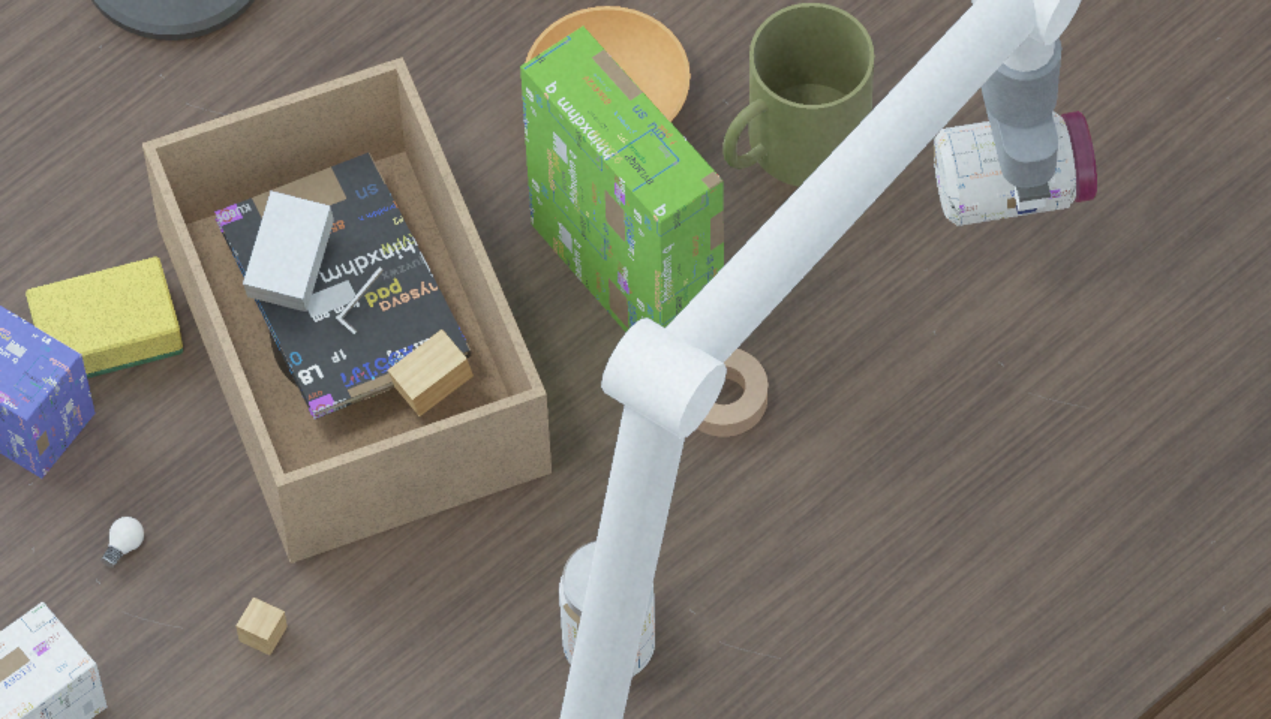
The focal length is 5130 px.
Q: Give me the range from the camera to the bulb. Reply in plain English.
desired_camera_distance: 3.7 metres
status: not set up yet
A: The bulb sits 3.67 metres from the camera.
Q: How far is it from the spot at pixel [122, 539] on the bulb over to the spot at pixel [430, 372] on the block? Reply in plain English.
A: A string stretched from the spot at pixel [122, 539] on the bulb to the spot at pixel [430, 372] on the block would measure 0.25 metres.
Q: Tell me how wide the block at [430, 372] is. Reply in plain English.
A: The physical width of the block at [430, 372] comes out to 0.05 metres.
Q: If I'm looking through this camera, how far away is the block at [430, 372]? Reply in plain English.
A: The camera depth at the block at [430, 372] is 3.65 metres.
